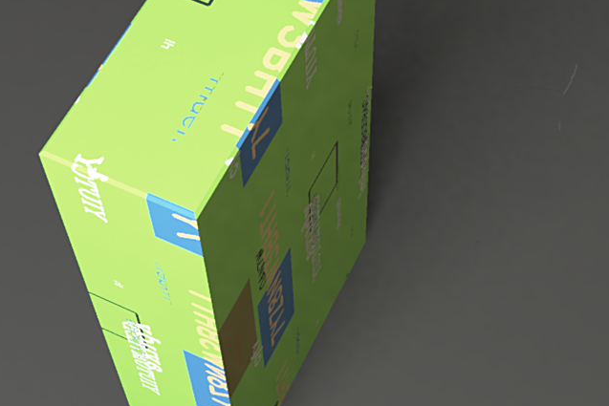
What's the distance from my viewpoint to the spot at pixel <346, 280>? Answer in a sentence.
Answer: Measured from the camera, the spot at pixel <346, 280> is 43 cm away.
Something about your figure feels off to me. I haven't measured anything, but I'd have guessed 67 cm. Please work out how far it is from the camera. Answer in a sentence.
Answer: The camera sees the spot at pixel <346, 280> at a depth of 43 cm.
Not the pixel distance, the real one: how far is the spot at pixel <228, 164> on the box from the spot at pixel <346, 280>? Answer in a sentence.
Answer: The distance from the spot at pixel <228, 164> on the box to the spot at pixel <346, 280> is 16.9 cm.
